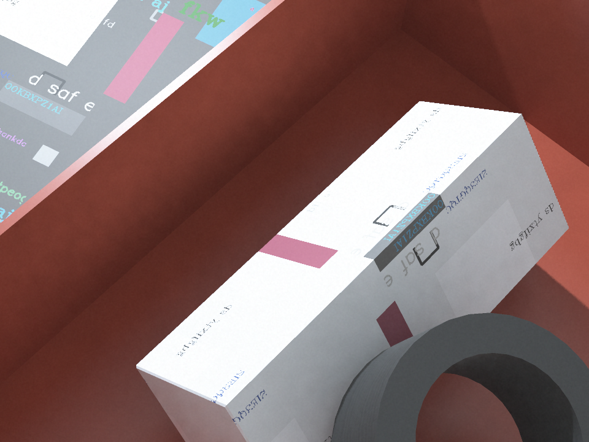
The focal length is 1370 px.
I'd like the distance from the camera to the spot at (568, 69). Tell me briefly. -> The spot at (568, 69) sits about 68.4 centimeters away.
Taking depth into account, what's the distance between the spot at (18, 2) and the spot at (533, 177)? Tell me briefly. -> Just about 31 centimeters.
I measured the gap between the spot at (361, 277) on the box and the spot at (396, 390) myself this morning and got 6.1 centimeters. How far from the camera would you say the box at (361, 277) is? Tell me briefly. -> 57.7 centimeters from the camera.
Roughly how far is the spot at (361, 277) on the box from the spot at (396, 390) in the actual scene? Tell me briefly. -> From what you told me, 6.1 centimeters.
